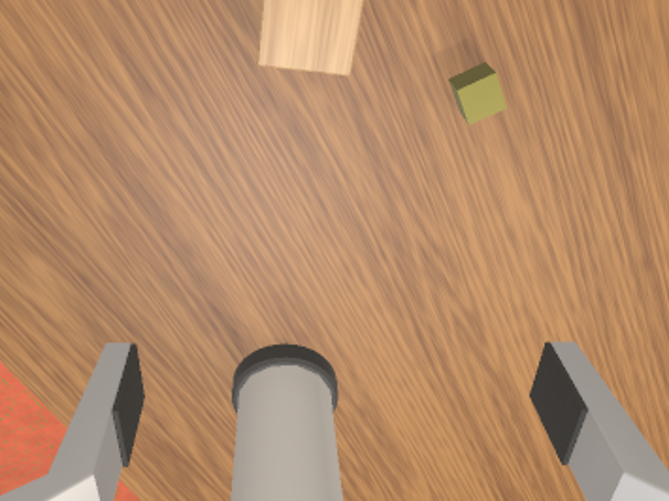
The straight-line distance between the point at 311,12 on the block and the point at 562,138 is 20.1 cm.
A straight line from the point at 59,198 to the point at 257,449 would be 22.5 cm long.
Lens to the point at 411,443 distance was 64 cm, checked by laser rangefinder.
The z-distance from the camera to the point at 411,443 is 64 cm.
